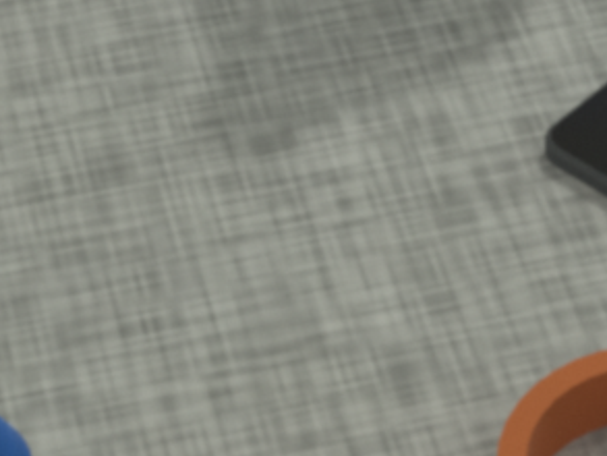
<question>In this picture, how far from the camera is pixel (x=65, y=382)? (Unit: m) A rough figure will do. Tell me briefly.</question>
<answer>Somewhere near 0.99 m.</answer>
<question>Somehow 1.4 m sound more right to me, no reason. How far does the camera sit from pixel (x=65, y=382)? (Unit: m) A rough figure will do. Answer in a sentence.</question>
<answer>The depth is 0.99 m.</answer>
